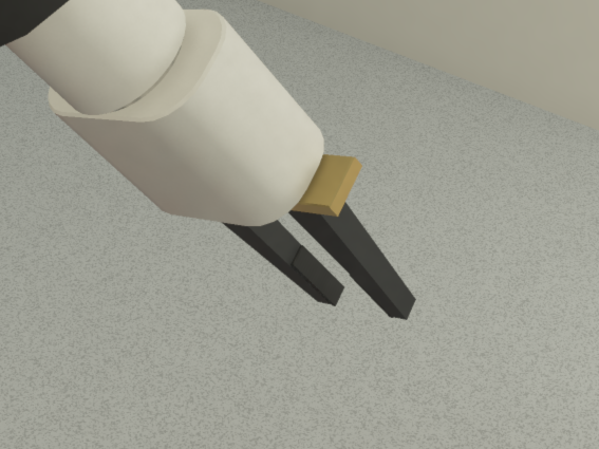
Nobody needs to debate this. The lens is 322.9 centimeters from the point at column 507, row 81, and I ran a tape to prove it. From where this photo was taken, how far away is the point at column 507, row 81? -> The point at column 507, row 81 sits 322.9 centimeters from the camera.
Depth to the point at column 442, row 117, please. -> The camera sees the point at column 442, row 117 at a depth of 311.3 centimeters.
